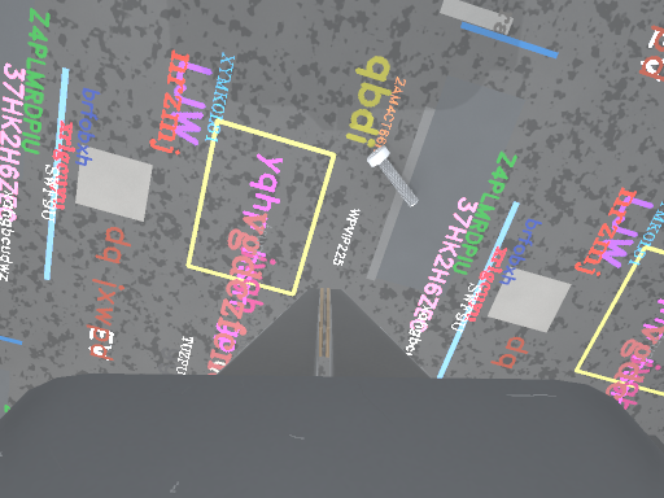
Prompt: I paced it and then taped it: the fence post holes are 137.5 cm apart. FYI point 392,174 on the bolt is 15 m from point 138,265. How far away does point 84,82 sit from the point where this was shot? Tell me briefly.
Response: Estimated at 24.3 cm.

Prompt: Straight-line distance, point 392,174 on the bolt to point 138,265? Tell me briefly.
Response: It looks closer to 14.9 cm, so I'd double-check that 15 m.

